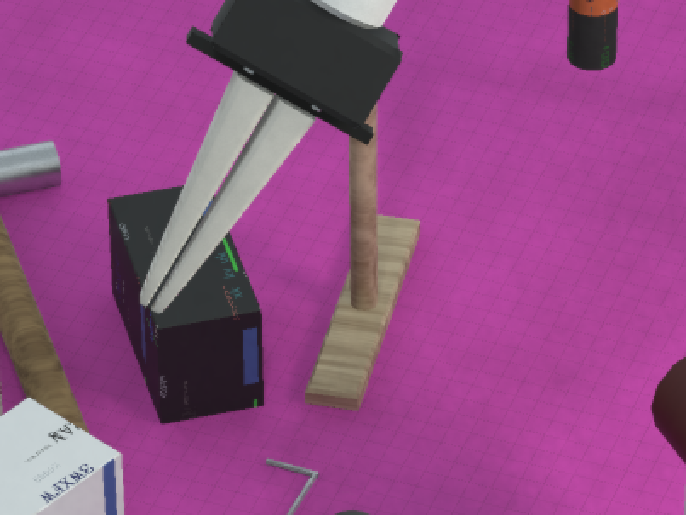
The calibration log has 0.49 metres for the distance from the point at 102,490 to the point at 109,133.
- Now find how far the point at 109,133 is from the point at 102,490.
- 0.49 metres.
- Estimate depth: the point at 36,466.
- 2.28 metres.
